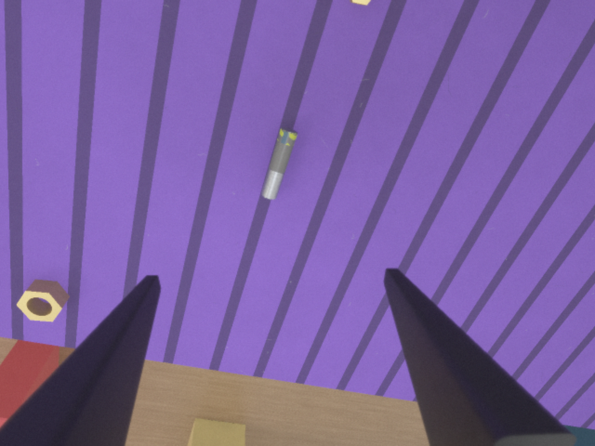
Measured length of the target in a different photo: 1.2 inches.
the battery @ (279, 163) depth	9.3 inches
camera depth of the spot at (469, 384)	3.3 inches
